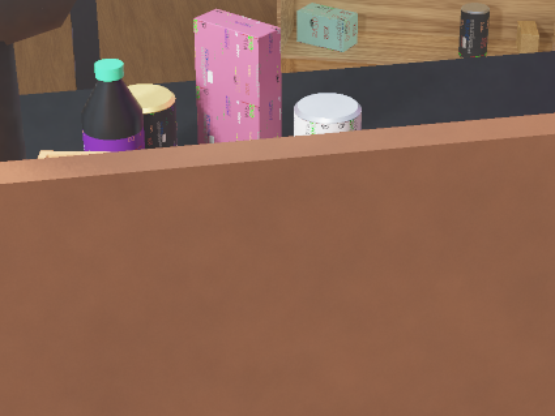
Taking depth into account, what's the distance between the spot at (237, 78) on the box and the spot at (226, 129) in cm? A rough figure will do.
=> about 7 cm
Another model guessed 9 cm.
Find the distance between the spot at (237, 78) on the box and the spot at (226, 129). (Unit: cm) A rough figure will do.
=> about 7 cm
